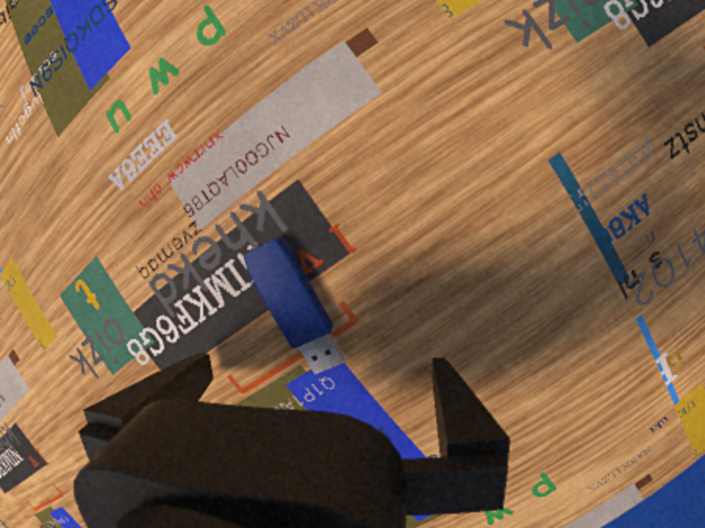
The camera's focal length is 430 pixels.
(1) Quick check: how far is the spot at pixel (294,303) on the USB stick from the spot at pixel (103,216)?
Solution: Straight line: 0.085 metres.
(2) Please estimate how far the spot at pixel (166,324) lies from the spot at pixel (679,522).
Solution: I get 2.002 metres.
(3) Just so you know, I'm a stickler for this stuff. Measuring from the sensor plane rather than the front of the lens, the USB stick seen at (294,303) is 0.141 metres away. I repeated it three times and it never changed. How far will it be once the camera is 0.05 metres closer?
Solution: It works out to 0.091 metres.
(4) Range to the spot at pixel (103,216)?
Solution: The camera is 0.15 metres from the spot at pixel (103,216).
